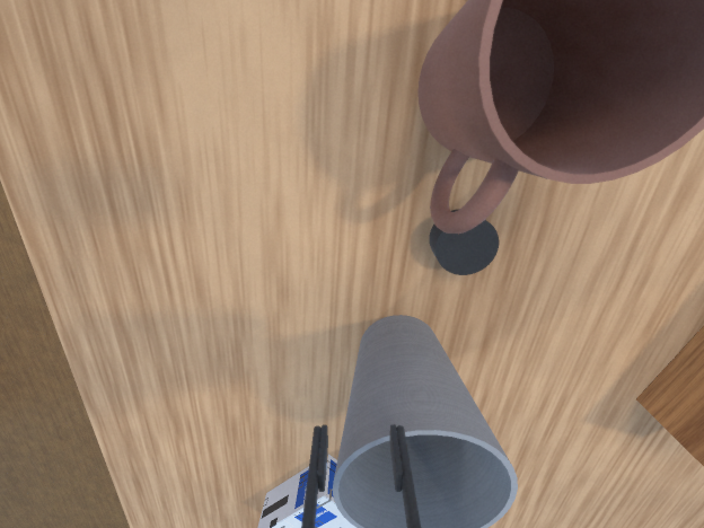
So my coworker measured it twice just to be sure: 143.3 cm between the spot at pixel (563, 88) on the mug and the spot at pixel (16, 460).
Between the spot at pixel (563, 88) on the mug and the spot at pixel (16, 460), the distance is 143.3 cm.
